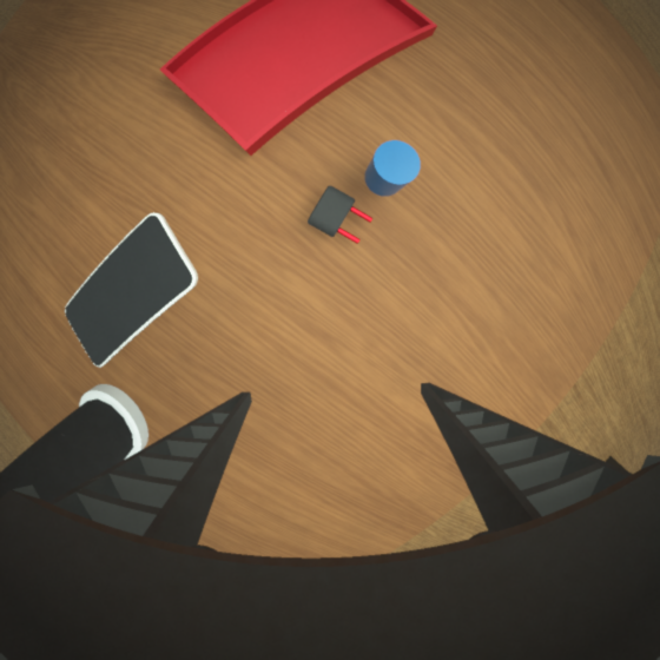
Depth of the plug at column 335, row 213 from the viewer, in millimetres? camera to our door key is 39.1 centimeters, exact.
Roughly 205 mm from the viewpoint.

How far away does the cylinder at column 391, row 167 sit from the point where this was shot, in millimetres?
About 171 mm from the camera.

